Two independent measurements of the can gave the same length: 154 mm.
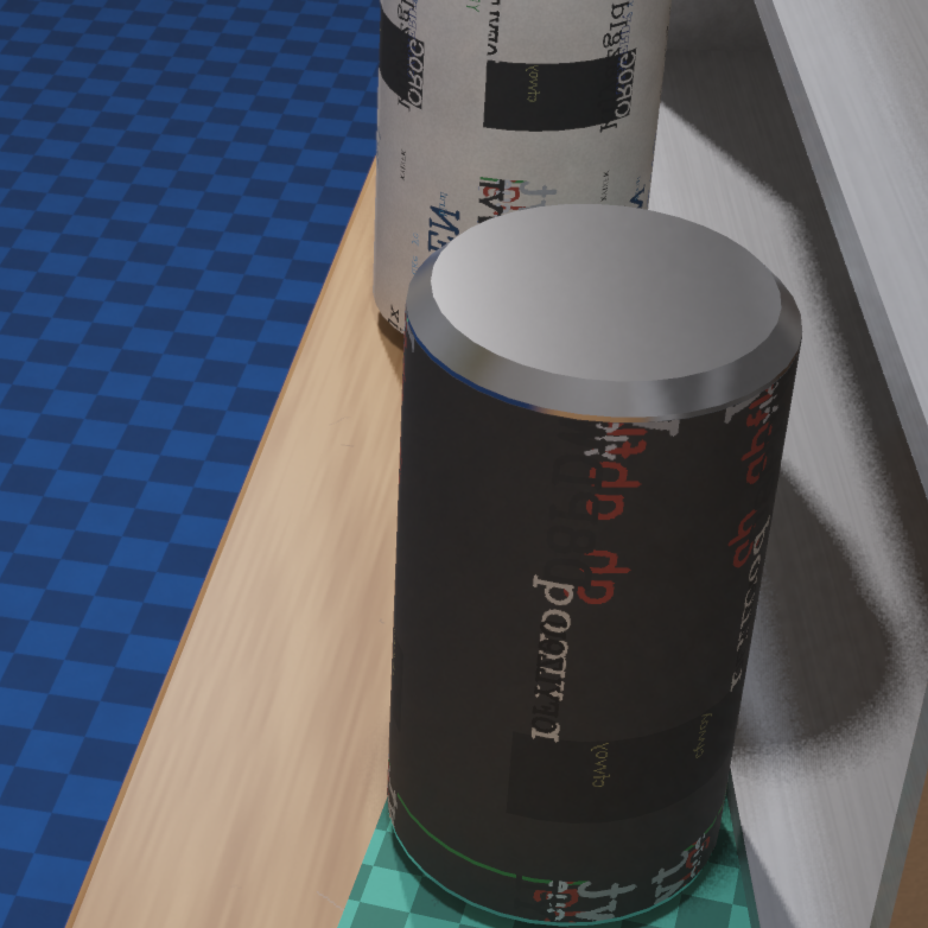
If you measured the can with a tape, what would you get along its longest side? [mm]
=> 154 mm
